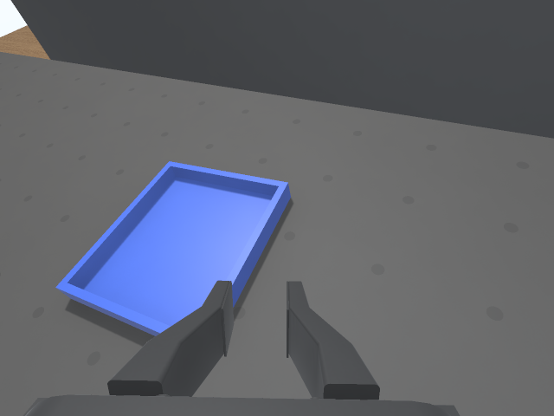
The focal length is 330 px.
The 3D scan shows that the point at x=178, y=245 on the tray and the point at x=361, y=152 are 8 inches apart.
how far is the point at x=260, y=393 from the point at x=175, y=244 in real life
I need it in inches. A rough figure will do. 6 inches
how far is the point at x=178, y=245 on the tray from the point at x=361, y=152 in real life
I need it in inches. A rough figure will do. 8 inches
